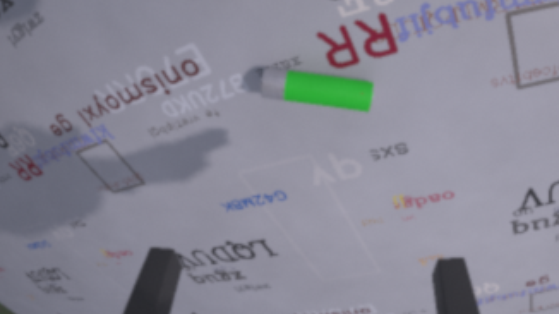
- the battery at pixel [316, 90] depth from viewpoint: 18.5cm.
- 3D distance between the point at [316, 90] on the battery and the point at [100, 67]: 11.8cm.
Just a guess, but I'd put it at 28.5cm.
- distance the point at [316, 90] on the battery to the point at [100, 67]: 11.8cm.
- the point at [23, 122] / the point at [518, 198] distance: 32.6cm.
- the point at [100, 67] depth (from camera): 21.3cm.
